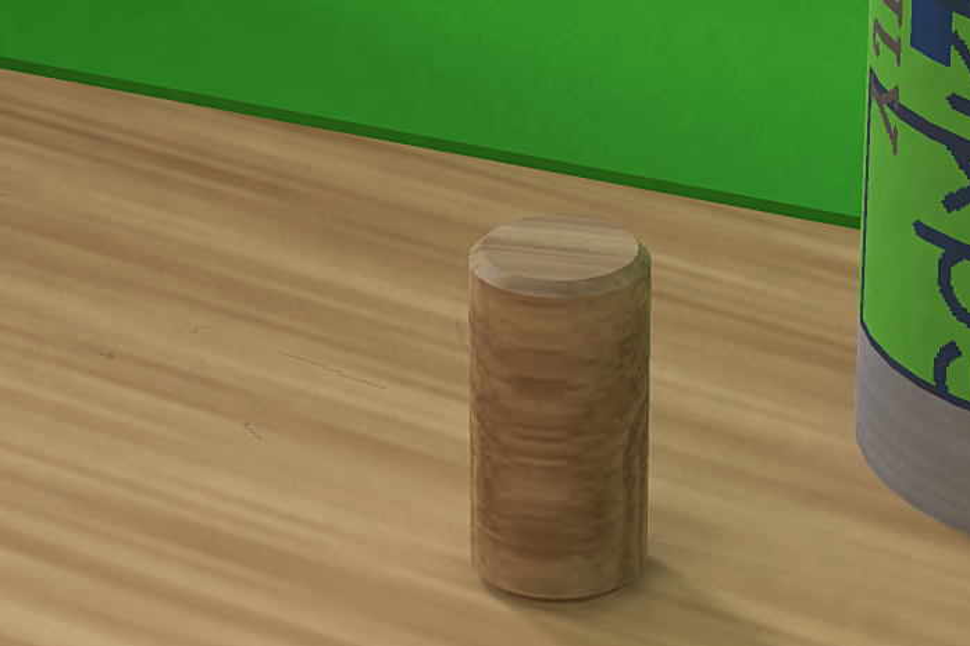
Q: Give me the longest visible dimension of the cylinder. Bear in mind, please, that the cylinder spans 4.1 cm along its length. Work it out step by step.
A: Actual size ~ 4.1 cm (given)
There's nothing to calculate: the length is 4.1 cm.
